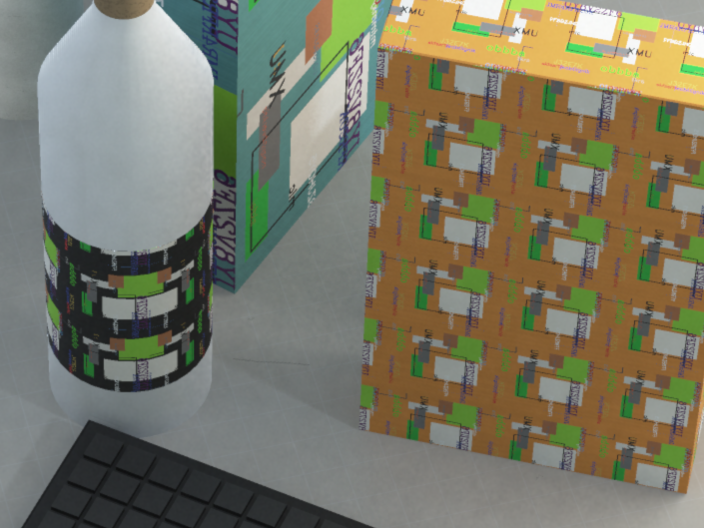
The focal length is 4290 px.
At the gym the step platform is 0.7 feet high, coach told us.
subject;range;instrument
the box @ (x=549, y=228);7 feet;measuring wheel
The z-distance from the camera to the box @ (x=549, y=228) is 7 feet.
